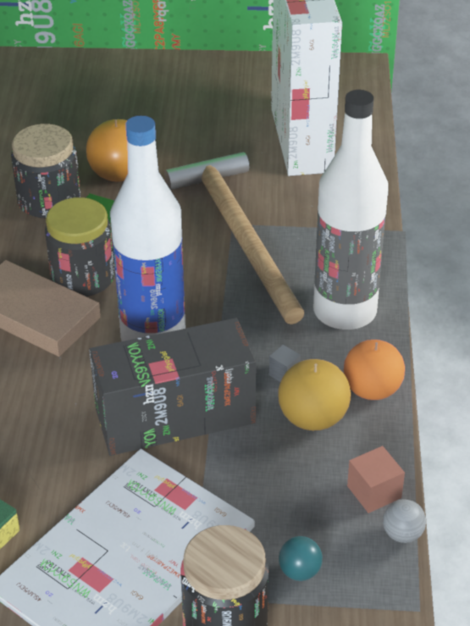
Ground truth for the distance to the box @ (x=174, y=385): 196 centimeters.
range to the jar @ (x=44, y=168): 235 centimeters
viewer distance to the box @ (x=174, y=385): 196 centimeters
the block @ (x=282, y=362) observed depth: 210 centimeters
